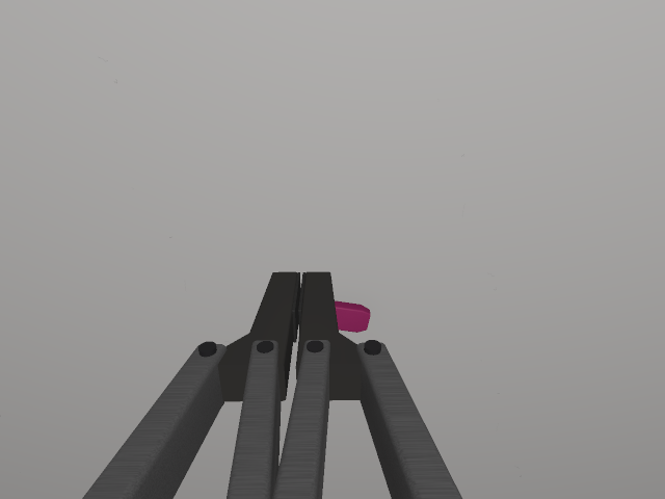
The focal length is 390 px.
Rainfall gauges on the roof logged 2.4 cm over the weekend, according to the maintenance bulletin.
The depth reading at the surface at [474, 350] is 27.5 cm.
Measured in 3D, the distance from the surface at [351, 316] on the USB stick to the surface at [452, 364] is 8.7 cm.
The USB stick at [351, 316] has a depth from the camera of 25.1 cm.
